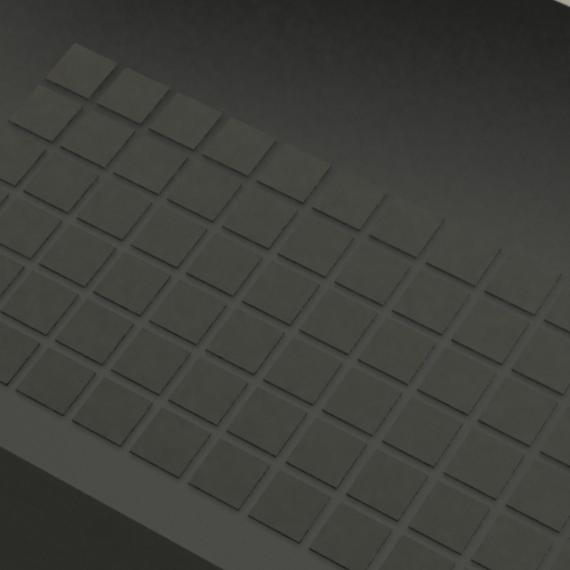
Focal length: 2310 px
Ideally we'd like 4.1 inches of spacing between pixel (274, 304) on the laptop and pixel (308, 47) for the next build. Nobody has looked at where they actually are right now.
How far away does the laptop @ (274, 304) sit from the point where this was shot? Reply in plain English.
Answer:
That's 25.6 inches.
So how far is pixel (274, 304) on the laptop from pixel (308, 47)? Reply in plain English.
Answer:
roughly 3.8 inches
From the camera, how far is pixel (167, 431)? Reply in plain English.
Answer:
Roughly 24.8 inches.
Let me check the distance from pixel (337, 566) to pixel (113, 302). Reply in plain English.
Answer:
Looks like 4.1 inches.
